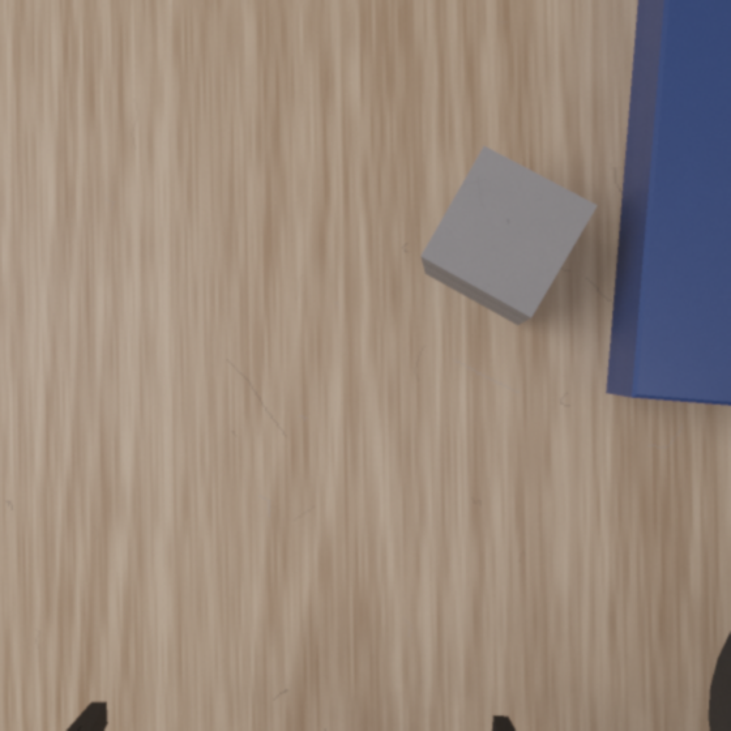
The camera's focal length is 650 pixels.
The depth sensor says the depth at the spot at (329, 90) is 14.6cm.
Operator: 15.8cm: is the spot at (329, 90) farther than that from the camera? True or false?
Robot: False.
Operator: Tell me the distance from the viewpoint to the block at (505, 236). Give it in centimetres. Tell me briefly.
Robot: It's 11.8cm away.
